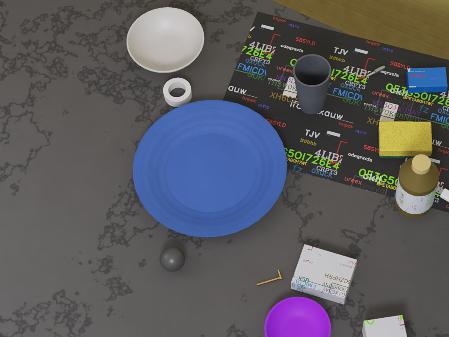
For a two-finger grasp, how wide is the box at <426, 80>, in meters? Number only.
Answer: 0.05
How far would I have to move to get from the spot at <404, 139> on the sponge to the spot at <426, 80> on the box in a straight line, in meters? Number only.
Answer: 0.13
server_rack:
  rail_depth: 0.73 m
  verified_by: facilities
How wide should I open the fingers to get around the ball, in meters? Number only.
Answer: 0.04
